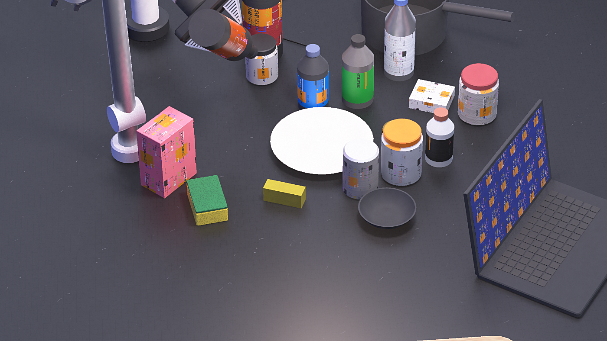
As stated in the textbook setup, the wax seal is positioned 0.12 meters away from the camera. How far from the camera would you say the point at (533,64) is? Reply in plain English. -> Its depth is about 4.34 meters.
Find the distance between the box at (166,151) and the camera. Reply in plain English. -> Looks like 3.95 meters.
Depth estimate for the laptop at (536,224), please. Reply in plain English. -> The depth is 3.93 meters.
